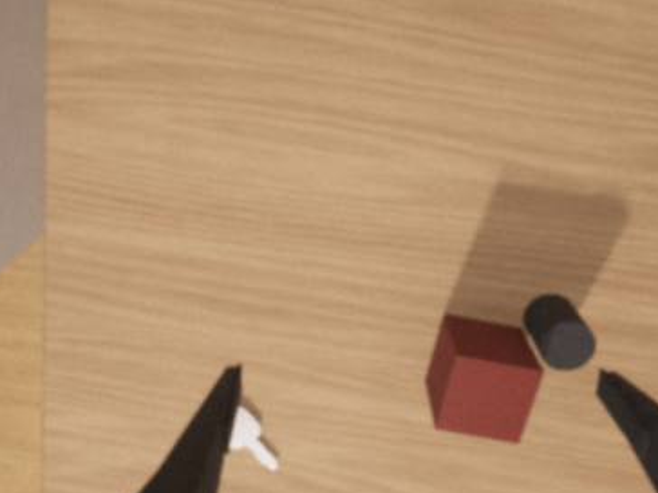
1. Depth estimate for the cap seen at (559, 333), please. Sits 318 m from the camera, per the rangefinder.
That 318 m doesn't fit this picture. I'd estimate 318 millimeters.
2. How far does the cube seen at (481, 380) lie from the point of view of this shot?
It's about 316 millimeters away.
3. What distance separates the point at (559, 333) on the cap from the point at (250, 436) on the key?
Approximately 177 millimeters.
